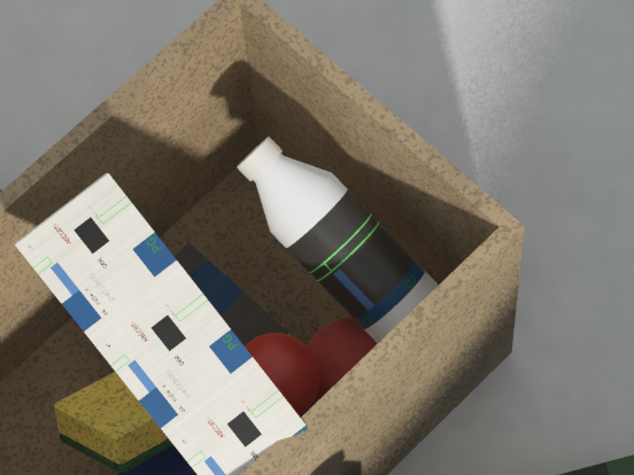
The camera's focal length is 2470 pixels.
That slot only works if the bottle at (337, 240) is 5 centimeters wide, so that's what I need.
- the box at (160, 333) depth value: 151 centimeters
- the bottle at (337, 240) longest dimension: 15 centimeters
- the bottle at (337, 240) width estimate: 6 centimeters
